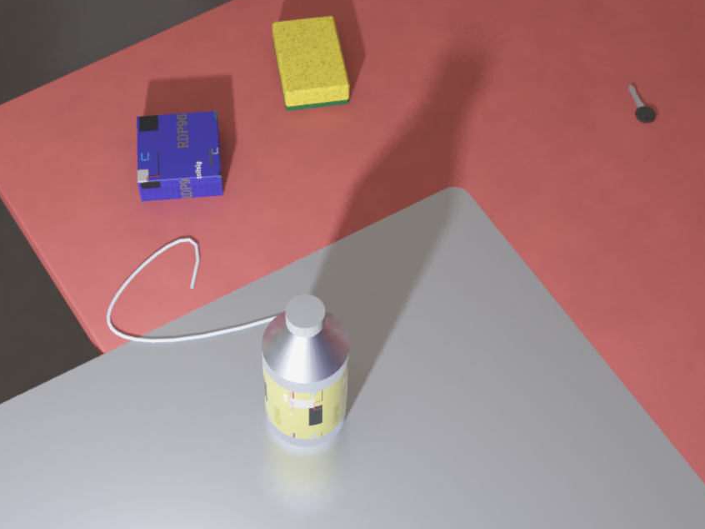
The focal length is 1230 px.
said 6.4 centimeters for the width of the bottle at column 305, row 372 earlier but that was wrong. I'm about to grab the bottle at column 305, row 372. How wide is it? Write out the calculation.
Distance ≈ 95.7 cm
Opposite edges: (263, 370), (347, 370)
Size in pixels = 347 − 263 = 84 px
Physical size = distance × size in pixels / focal length = 95.7 × 84 / 1230 = 6.5 cm
